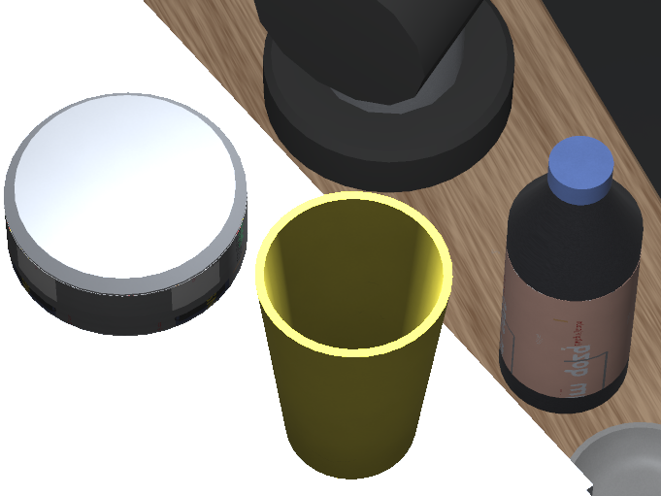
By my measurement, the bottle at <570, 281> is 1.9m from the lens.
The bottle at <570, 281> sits 1.9m from the camera.
